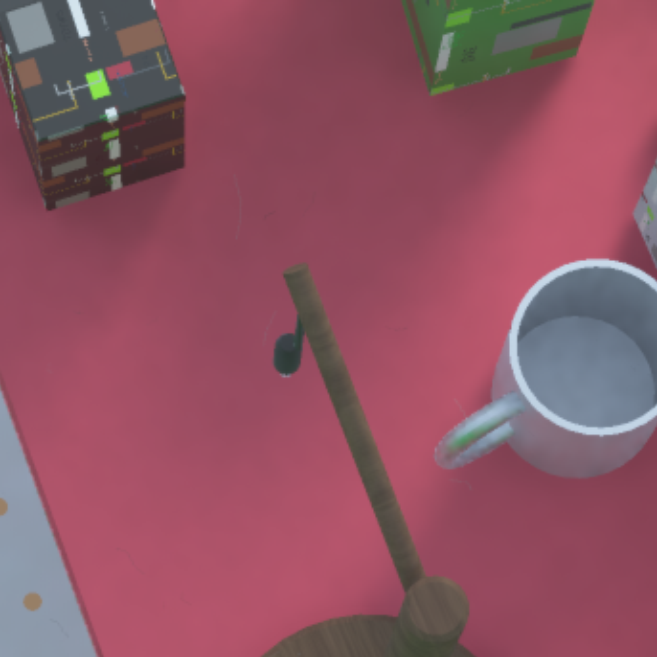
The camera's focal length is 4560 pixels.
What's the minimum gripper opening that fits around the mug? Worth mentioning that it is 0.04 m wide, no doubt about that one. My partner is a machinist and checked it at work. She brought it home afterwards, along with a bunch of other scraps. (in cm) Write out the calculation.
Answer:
Physical size = 4.0 cm (as stated)
So the width is 4.0 cm.
